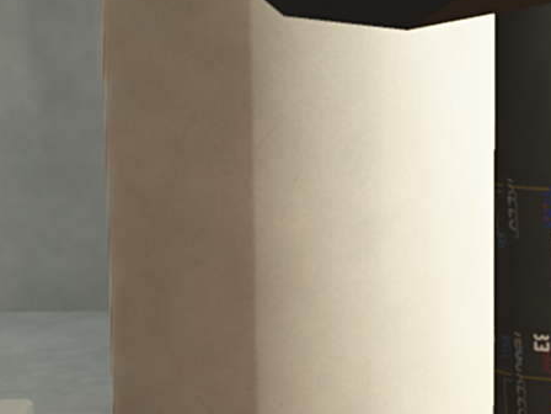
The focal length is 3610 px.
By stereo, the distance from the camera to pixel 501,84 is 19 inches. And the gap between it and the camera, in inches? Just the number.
19

